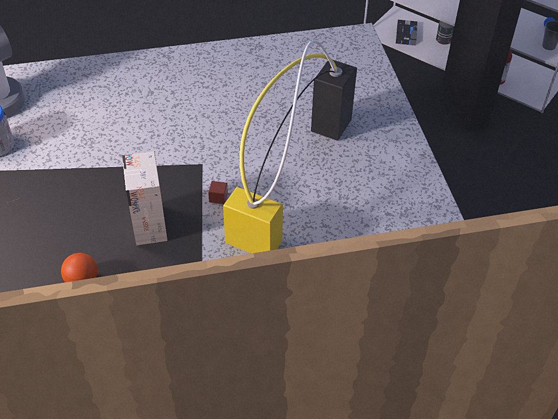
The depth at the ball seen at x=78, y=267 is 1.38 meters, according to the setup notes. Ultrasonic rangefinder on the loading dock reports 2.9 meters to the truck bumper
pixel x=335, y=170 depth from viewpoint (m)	1.62
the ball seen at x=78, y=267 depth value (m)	1.38
